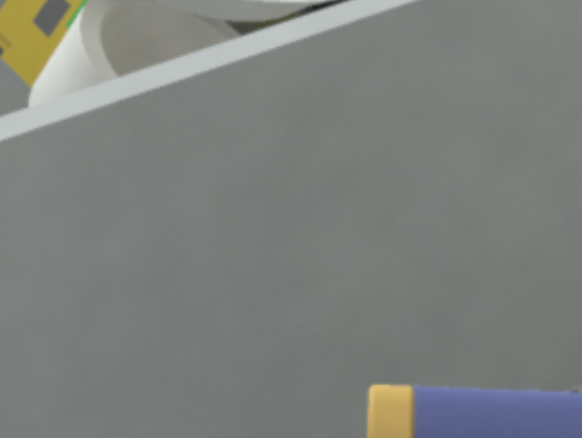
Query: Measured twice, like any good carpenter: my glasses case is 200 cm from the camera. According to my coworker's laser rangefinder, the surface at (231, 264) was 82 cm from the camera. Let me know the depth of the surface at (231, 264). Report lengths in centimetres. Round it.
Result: 82 cm
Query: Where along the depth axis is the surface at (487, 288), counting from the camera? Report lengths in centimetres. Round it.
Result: 92 cm
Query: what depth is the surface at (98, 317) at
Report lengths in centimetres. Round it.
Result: 79 cm
